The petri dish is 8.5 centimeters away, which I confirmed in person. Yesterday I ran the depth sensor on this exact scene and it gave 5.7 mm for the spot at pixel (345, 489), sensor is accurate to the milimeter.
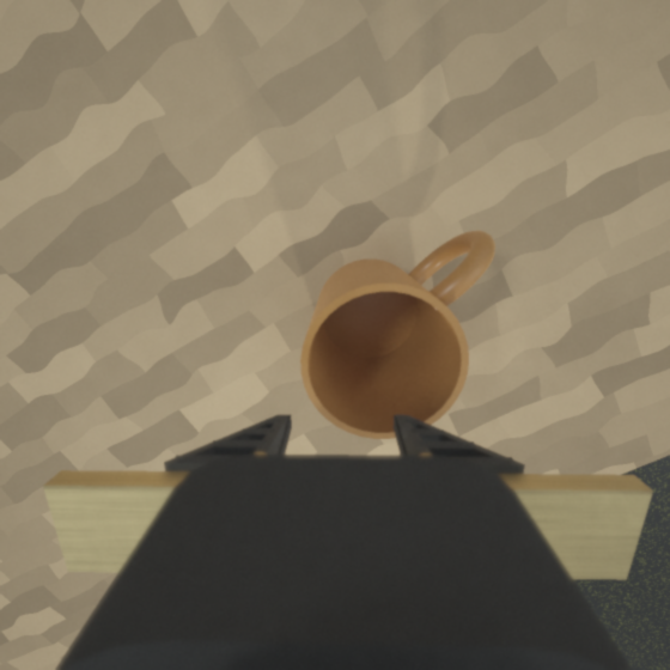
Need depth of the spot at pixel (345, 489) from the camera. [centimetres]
It looks closer to 5.7 centimeters, so I'd double-check that 5.7 mm.
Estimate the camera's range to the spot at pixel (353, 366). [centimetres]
21.5 centimeters.
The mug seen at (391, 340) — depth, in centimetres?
23 centimeters.
